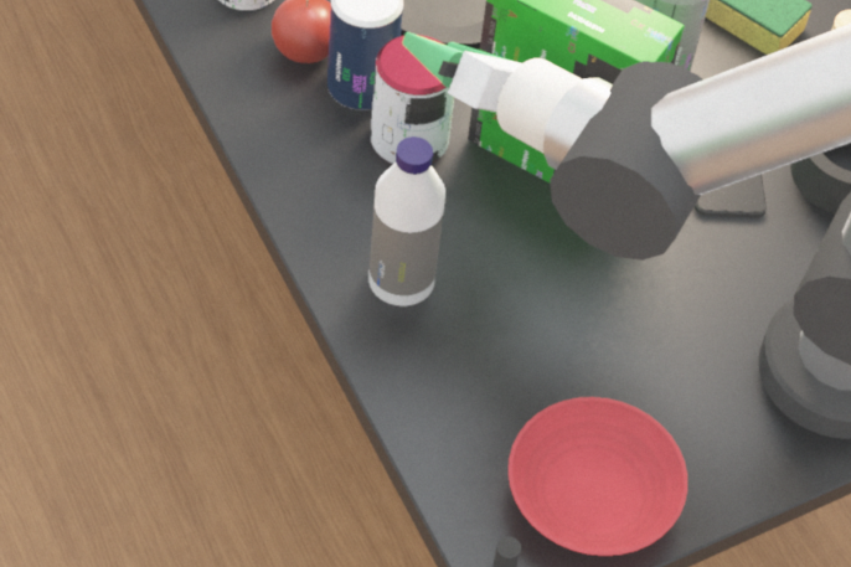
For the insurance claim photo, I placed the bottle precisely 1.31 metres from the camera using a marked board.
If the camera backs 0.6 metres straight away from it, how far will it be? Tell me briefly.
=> That would be 1.91 metres.
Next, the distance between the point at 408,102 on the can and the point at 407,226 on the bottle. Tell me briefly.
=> I get 0.13 metres.
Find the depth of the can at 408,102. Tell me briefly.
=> 1.41 metres from the camera.
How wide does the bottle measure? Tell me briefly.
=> 0.05 metres wide.
